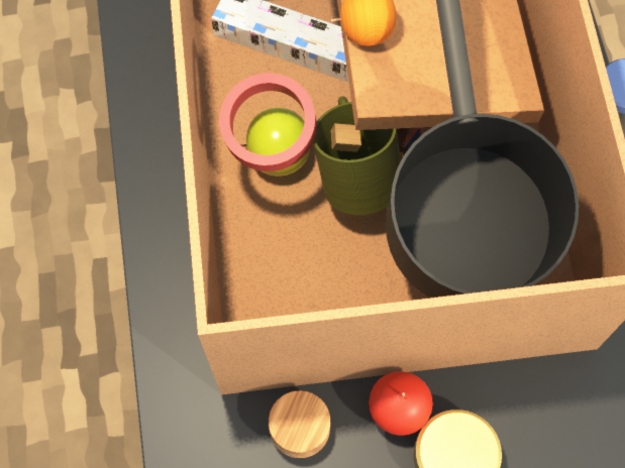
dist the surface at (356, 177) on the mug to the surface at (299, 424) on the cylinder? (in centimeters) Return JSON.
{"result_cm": 25.4}
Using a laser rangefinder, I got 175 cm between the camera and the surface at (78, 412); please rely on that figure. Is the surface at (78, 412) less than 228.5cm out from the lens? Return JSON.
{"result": true}
